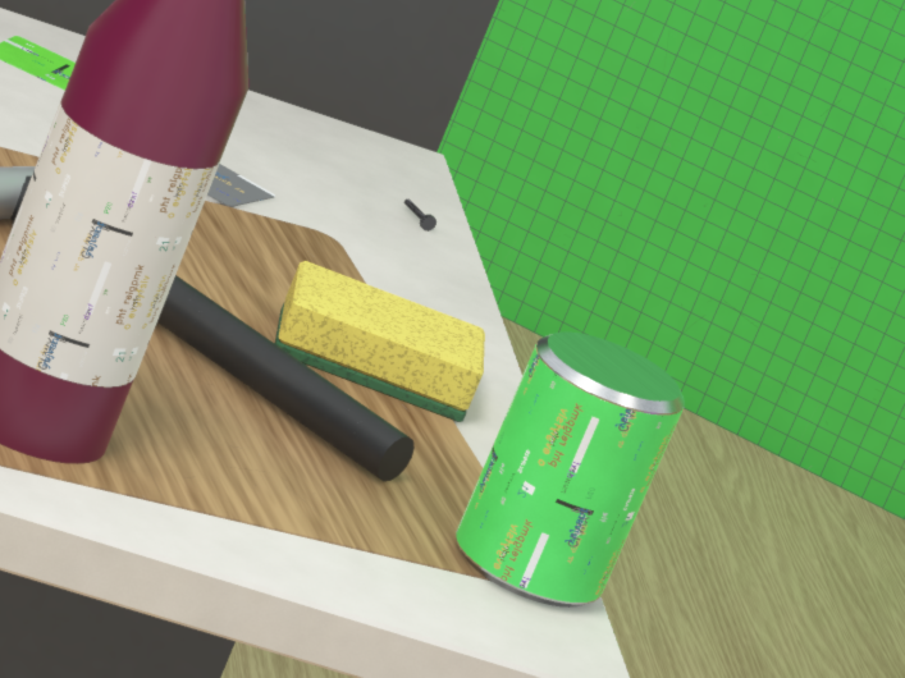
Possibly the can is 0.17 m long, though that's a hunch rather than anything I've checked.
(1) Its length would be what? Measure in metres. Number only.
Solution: 0.13
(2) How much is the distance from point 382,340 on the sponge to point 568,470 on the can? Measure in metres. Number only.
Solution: 0.22
